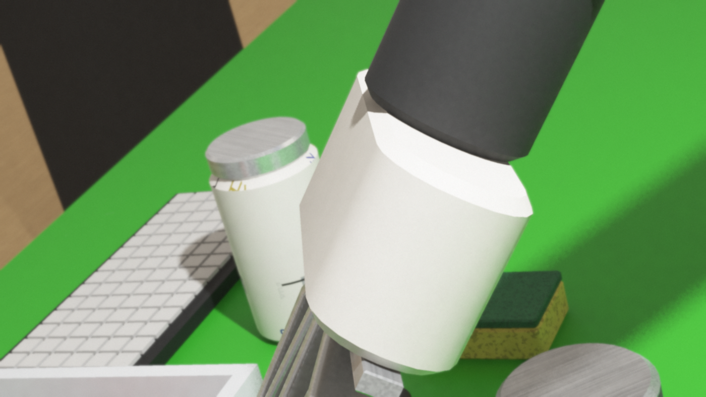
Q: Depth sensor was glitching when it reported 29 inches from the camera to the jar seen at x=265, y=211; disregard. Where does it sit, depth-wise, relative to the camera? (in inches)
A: roughly 31.6 inches
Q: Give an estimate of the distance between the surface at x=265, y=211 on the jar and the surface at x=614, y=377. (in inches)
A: roughly 9.9 inches
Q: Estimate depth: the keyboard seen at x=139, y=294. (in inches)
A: roughly 37.1 inches
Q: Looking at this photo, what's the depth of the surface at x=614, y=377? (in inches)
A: roughly 25.9 inches
